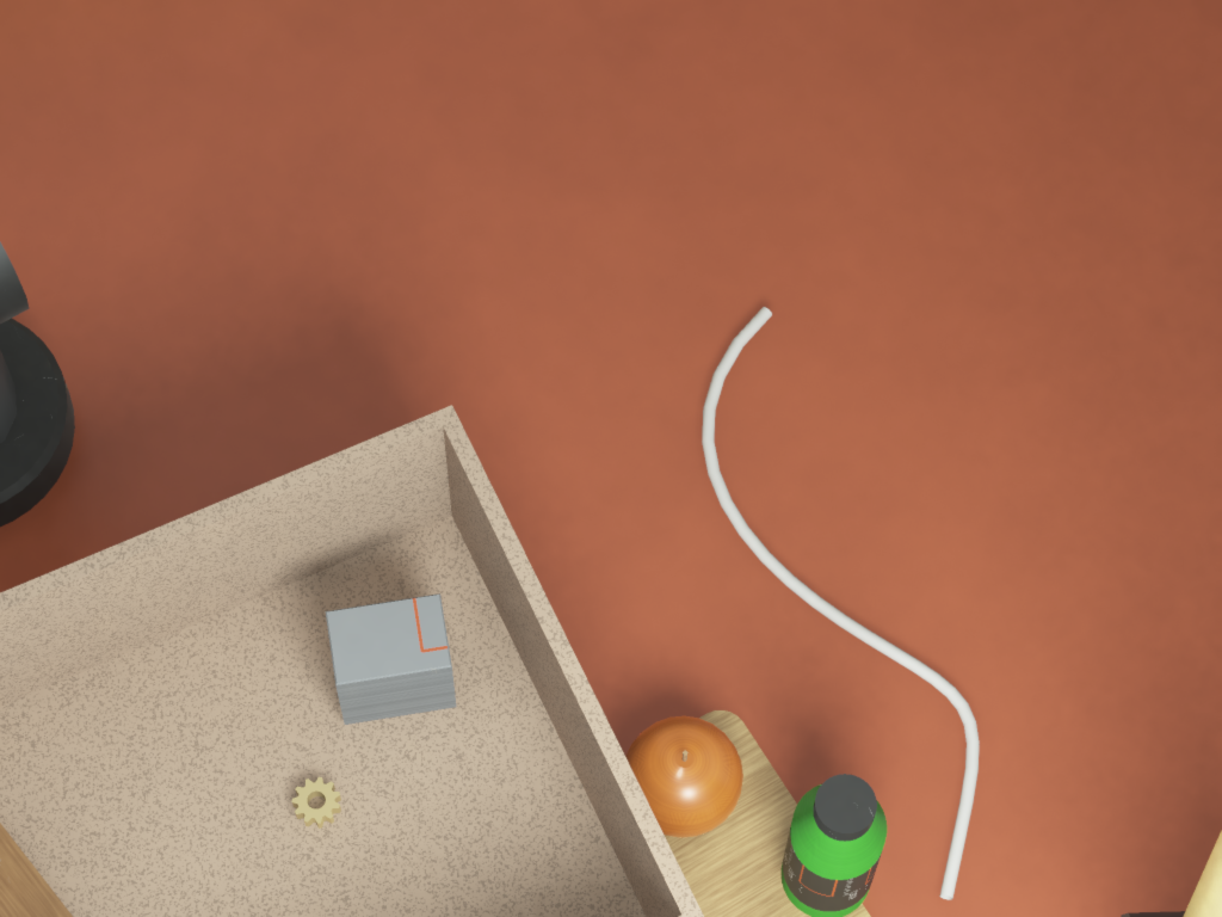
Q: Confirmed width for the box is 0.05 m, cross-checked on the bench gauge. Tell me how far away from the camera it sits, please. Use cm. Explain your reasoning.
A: Physical size: about 5.0 cm (given)
Endpoints: (333, 668), (448, 650)
Size in pixels = sqrt((448 - 333)^2 + (668 - 650)^2) = 116 px
Focal length: about 2950 px
Depth = focal length * physical size / size in pixels = 2950 * 5.0 / 116 = 127.2 cm
